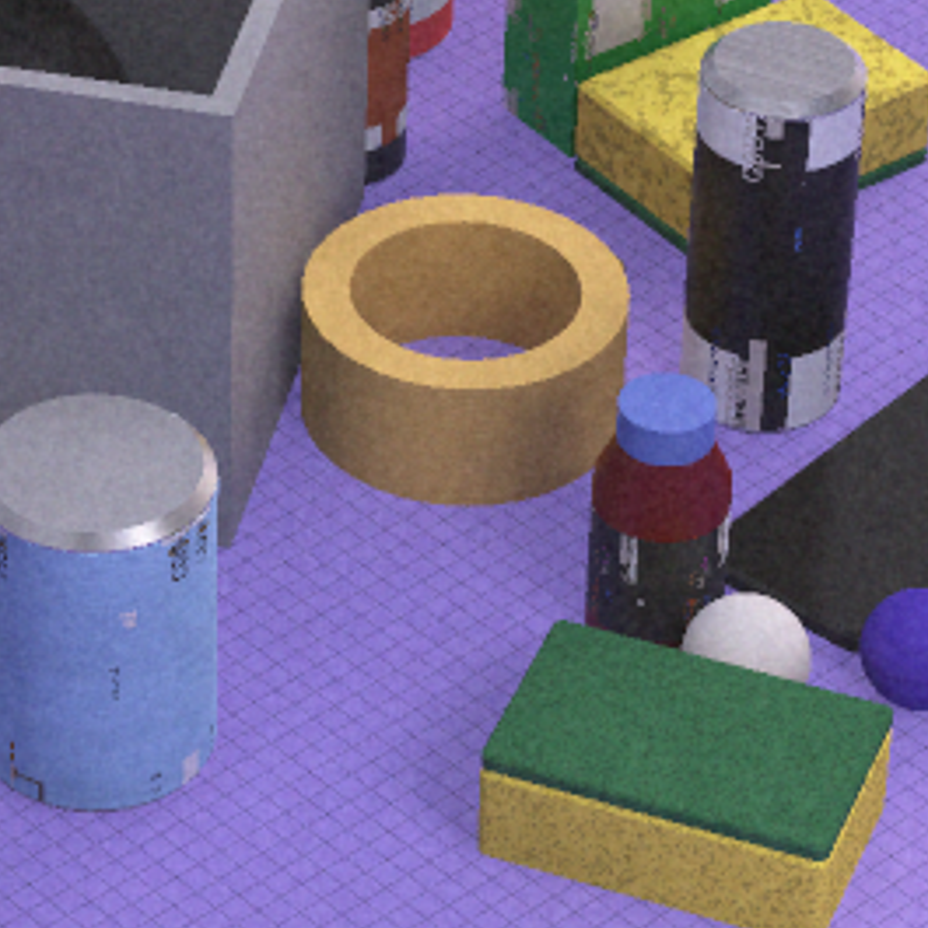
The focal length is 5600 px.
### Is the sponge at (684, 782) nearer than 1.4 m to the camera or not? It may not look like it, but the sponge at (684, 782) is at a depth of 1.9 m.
nope

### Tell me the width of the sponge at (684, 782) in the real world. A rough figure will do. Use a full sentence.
The true width of the sponge at (684, 782) is 0.1 m.

